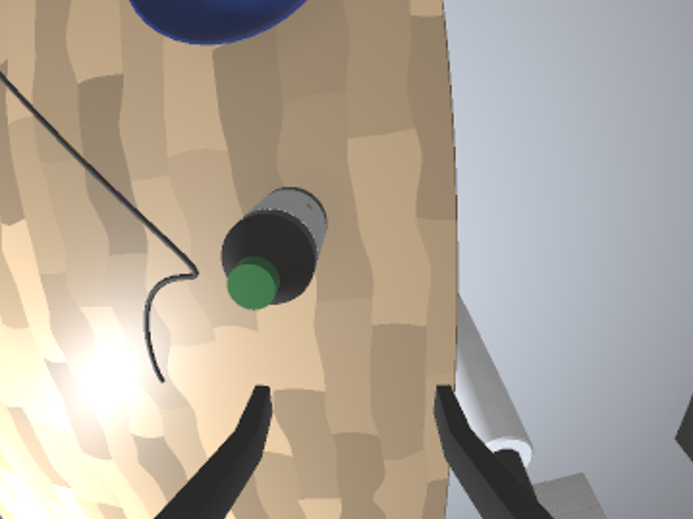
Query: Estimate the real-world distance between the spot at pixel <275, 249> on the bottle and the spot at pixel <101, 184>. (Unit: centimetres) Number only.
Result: 24.9
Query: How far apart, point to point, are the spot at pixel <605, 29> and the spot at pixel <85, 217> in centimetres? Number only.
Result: 141.6
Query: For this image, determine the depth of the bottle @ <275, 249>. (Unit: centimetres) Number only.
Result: 26
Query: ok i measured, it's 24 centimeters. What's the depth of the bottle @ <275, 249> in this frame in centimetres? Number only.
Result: 24
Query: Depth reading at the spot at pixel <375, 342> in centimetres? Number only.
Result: 39.1
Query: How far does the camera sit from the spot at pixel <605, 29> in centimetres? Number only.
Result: 91.4
